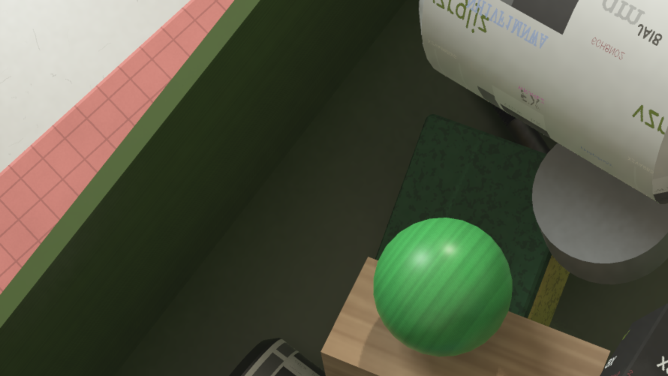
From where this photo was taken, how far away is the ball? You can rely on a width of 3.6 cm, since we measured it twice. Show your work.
Actual size = 3.6 cm, as given
Edges: (373, 287), (511, 287)
Size in pixels = 511 - 373 = 138 px
Focal length ≈ 1270 px
Distance = focal length · actual size / size in pixels = 1270 · 3.6 / 138 = 33.1 cm
